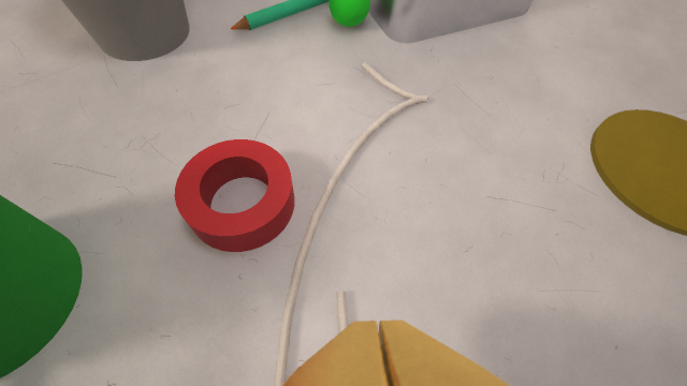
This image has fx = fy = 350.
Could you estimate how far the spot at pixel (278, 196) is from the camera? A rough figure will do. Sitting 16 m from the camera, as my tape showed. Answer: I think there's been a mix-up: it looks like 16 cm, not 16 m.
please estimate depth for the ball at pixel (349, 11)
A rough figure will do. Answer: 24 cm
